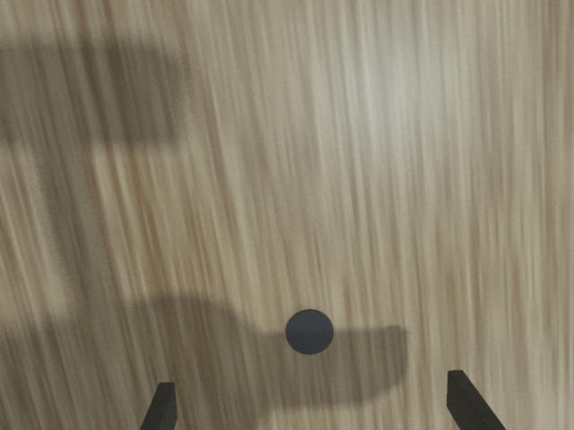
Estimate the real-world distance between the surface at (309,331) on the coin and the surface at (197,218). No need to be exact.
6 centimetres.
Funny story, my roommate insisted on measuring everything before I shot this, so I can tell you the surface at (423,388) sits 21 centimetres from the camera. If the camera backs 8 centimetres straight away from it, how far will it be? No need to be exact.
29 centimetres.
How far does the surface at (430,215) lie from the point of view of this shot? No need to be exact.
19 centimetres.
